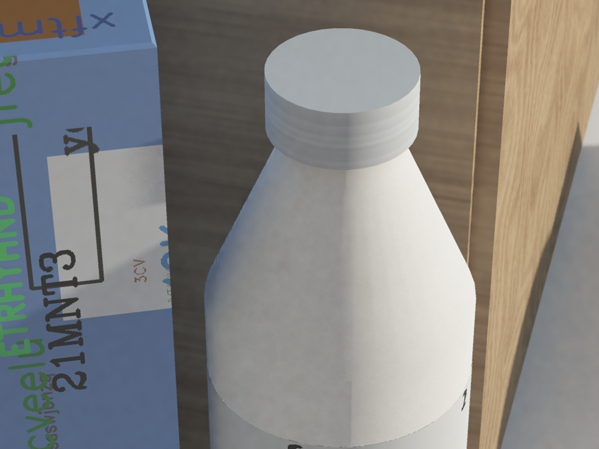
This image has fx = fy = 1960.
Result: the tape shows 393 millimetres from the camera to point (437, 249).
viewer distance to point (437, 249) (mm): 393
